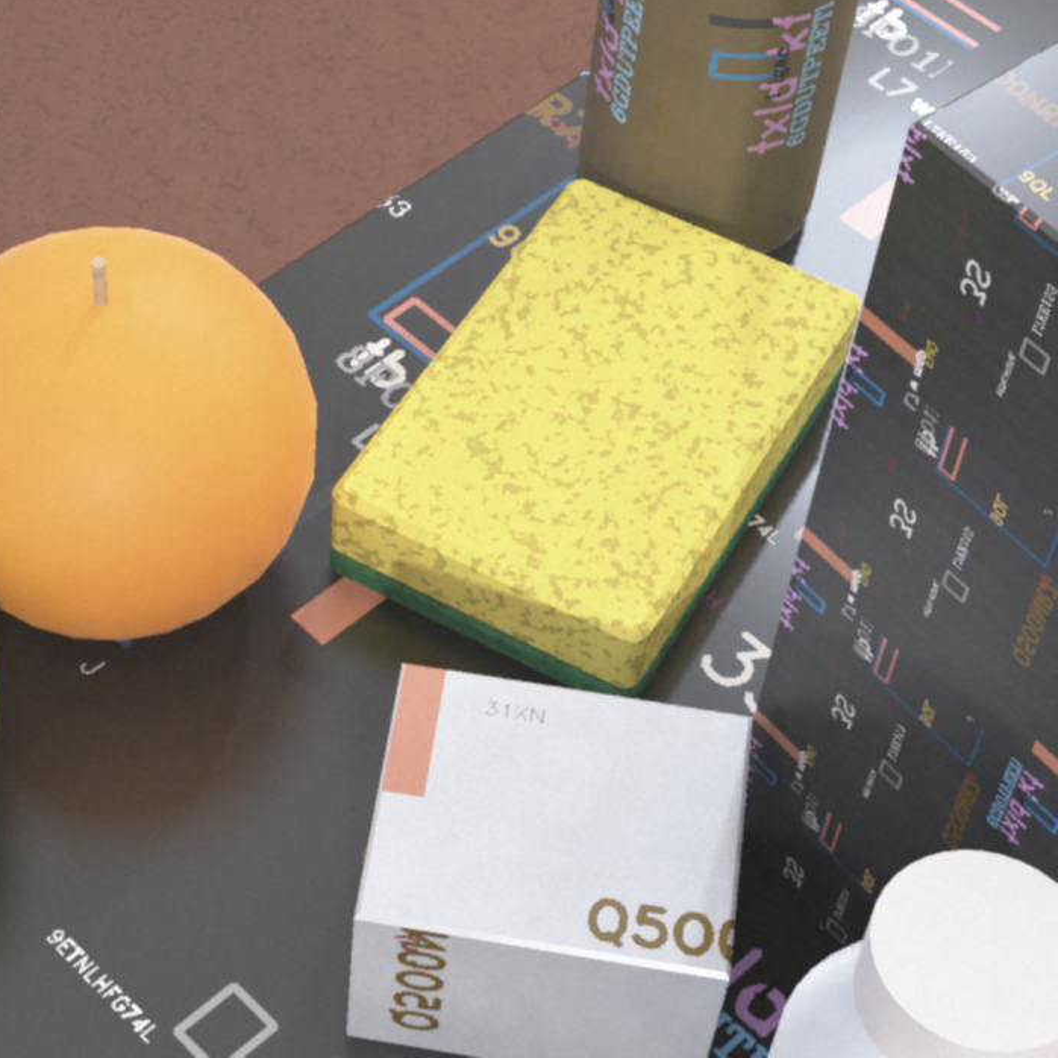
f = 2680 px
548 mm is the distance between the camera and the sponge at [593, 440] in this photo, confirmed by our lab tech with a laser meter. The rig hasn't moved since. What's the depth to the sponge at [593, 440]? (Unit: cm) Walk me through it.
Depth = 54.8 cm (from the question)
There's nothing to calculate: the depth is 54.8 cm.
